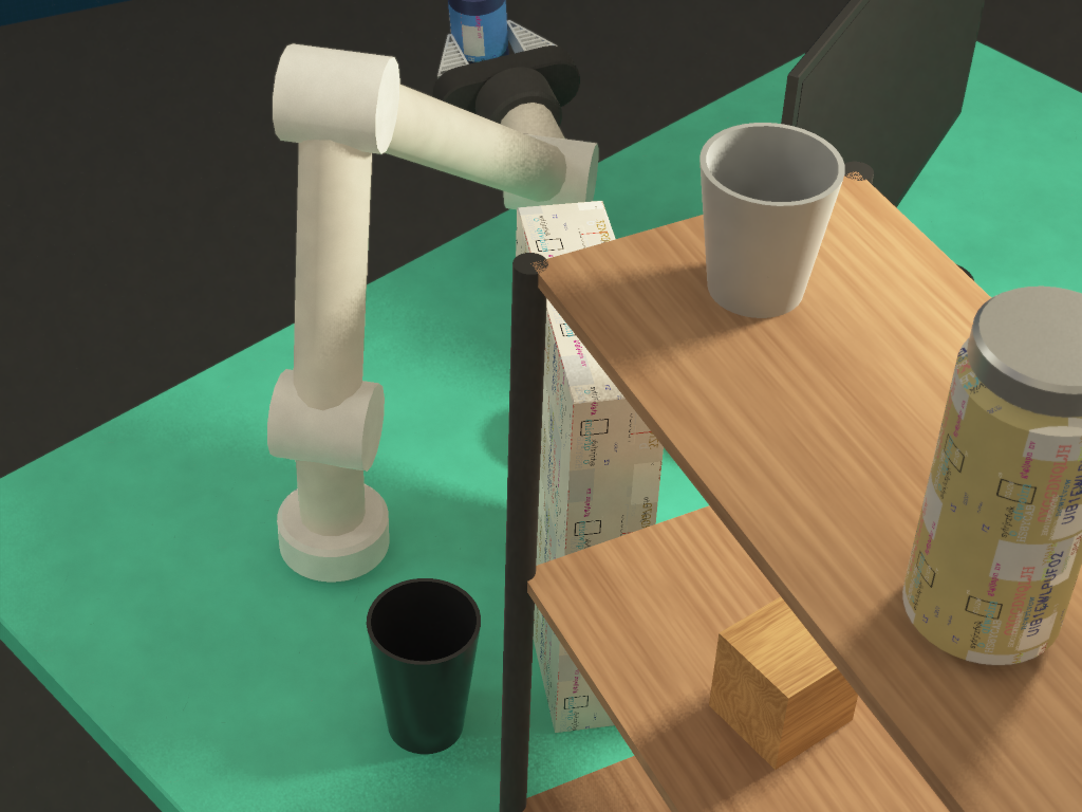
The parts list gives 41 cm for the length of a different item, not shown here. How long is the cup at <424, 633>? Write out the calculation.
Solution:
Depth ≈ 127.7 cm
Opposite edges: (423, 578), (423, 753)
Size in the image = 753 - 578 = 175 px
Focal length ≈ 1870 px
Actual size = depth × size in the image / focal length = 127.7 × 175 / 1870 = 12.0 cm
